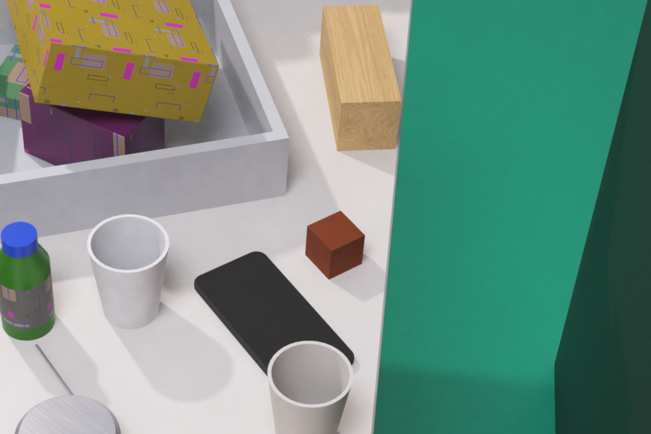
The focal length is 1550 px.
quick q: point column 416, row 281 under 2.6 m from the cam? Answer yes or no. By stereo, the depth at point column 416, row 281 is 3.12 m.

No

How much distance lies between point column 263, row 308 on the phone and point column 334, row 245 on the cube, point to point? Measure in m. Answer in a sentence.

It comes to 0.11 m.

